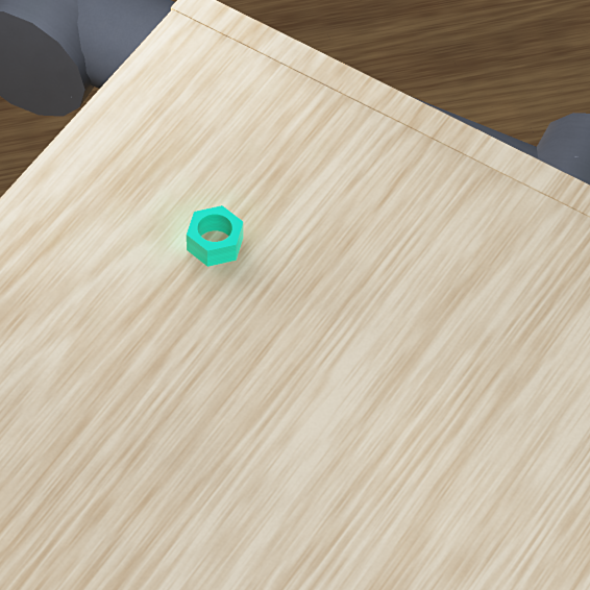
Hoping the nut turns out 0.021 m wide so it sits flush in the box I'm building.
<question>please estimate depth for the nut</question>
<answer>0.675 m.</answer>
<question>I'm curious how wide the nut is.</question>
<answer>0.014 m.</answer>
